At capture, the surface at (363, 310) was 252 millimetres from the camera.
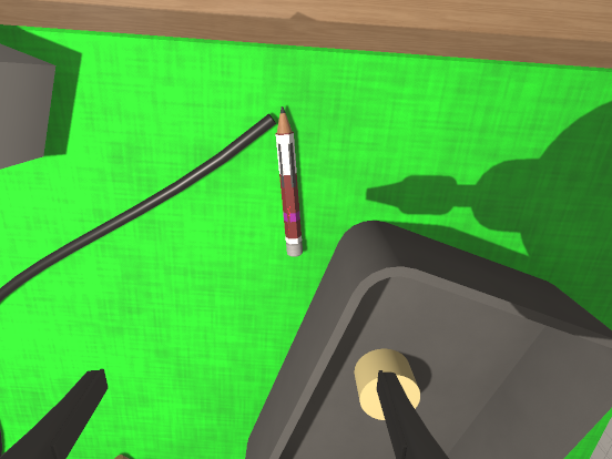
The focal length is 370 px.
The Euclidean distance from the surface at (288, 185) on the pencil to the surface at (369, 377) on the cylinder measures 137 millimetres.
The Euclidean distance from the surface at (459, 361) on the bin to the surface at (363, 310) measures 83 millimetres.
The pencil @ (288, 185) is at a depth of 212 millimetres.
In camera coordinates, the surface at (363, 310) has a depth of 252 millimetres.
